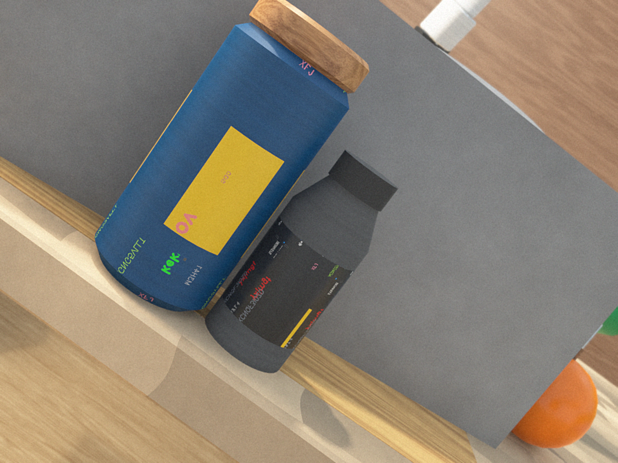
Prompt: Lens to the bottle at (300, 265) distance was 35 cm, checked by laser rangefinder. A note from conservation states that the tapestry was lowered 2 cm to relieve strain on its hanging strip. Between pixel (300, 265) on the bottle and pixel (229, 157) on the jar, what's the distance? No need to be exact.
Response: 6 cm.

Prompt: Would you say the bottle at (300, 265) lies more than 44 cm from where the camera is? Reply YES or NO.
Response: NO.

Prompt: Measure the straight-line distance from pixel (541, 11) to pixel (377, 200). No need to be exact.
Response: 316 cm.

